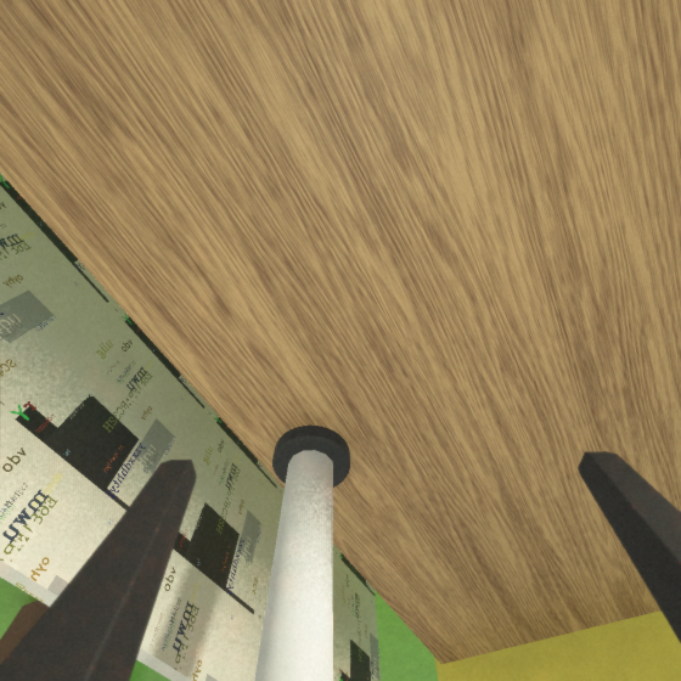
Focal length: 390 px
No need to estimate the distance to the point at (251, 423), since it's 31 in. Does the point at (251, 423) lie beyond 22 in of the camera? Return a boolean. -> True
